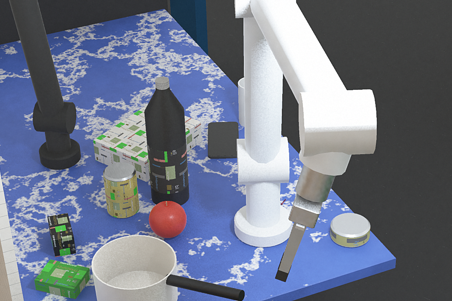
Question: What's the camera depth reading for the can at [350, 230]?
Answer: about 7.2 feet

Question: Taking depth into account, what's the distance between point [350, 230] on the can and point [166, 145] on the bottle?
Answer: about 1.4 feet

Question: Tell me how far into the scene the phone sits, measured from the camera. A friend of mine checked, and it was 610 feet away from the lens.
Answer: I think there's been a mix-up: it looks like 8.4 feet, not 610 feet.

